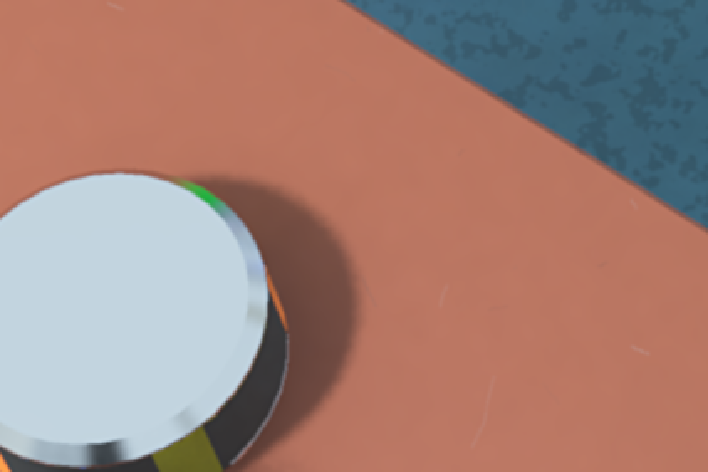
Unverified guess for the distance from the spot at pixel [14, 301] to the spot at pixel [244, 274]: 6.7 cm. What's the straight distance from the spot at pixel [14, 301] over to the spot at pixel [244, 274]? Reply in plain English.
Just about 5.9 cm.
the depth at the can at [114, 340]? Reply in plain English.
It's 92.9 cm away.
